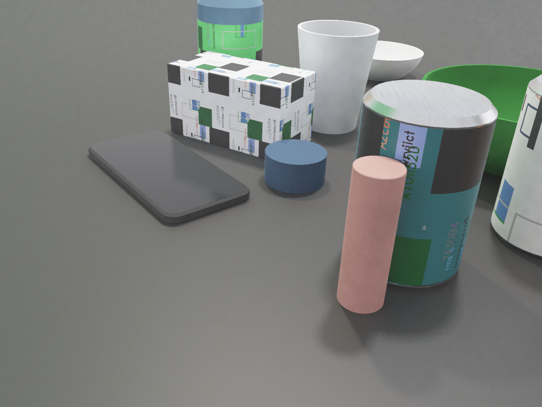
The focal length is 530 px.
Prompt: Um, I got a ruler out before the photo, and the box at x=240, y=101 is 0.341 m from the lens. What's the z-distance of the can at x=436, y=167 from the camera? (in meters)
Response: 0.204 m

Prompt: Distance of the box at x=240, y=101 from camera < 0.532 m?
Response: yep

